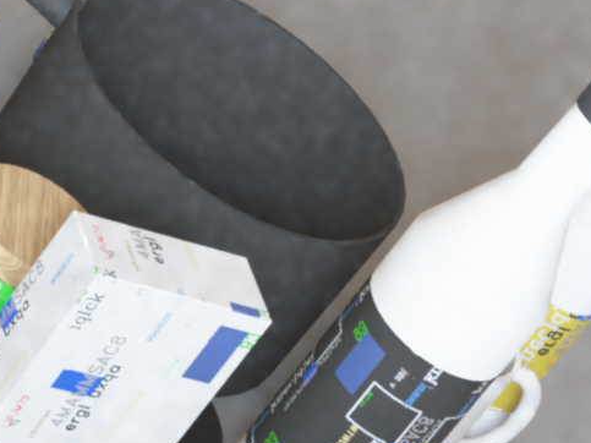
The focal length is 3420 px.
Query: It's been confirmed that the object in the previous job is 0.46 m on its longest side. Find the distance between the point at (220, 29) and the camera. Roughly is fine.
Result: 1.8 m.
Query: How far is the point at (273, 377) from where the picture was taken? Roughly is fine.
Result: 1.8 m.
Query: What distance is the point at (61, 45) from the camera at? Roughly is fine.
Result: 1.7 m.
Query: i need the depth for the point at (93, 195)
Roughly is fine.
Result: 1.7 m.
